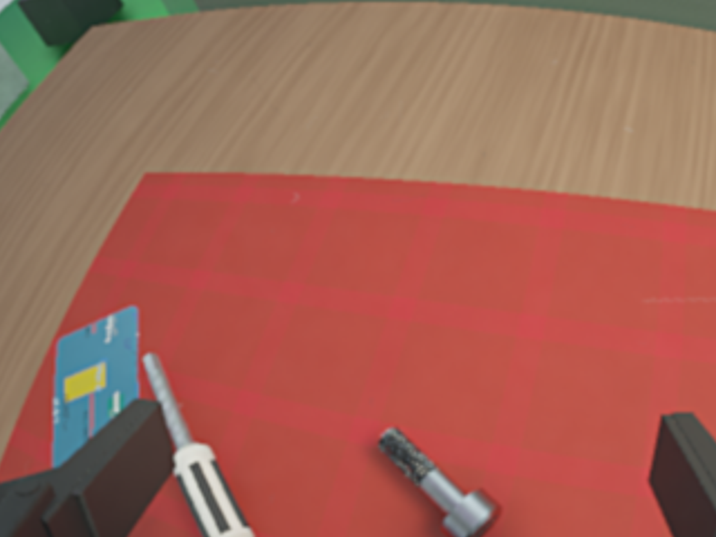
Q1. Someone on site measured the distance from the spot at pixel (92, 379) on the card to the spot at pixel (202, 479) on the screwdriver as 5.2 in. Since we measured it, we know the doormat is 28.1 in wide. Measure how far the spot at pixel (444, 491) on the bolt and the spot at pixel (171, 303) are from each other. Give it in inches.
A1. It comes to 8.5 in.

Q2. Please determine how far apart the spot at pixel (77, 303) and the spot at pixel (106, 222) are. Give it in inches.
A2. It comes to 2.9 in.

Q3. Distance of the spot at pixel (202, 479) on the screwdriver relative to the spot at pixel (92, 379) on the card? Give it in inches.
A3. 5.2 in

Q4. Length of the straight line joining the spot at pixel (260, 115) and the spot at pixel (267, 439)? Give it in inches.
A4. Straight line: 10.3 in.

